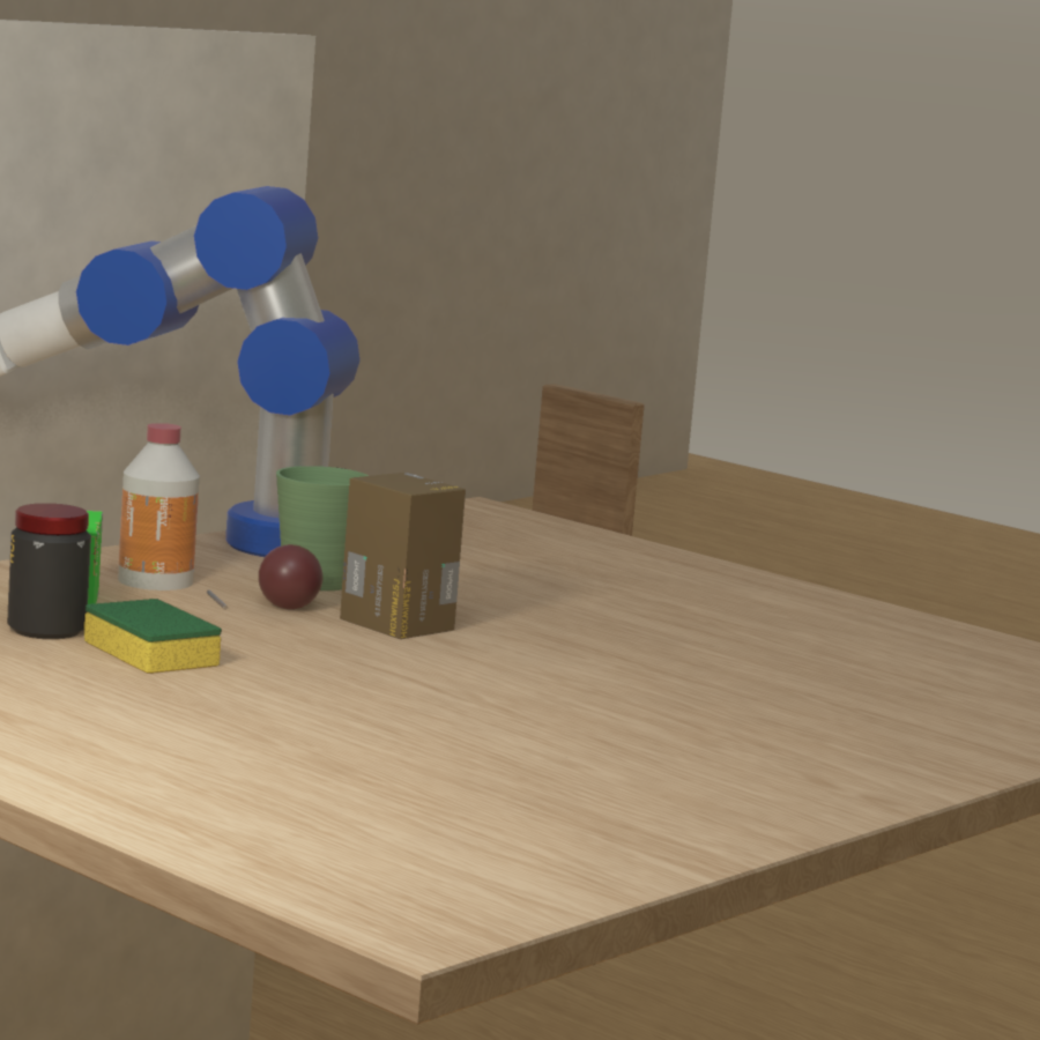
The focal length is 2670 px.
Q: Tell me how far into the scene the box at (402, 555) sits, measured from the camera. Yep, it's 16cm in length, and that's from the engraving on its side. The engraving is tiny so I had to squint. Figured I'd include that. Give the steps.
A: Physical size = 16.0 cm (as stated)
Endpoints: (396, 638), (408, 474)
Size in pixels = √((408 - 396)² + (638 - 474)²) = 164 px
Distance from the camera = focal length × physical size / size in pixels = 2670 × 16.0 / 164 = 260.5 cm
